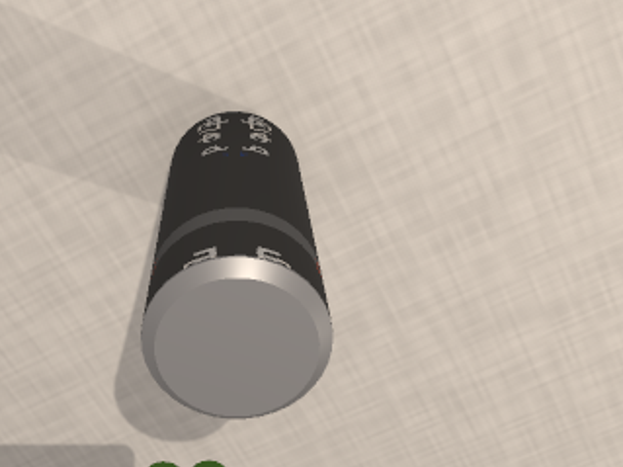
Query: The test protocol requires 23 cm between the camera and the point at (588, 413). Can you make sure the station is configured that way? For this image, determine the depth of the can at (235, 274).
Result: 21.2 cm
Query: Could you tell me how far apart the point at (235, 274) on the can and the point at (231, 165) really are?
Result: 7 cm
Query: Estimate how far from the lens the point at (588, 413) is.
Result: 41.4 cm
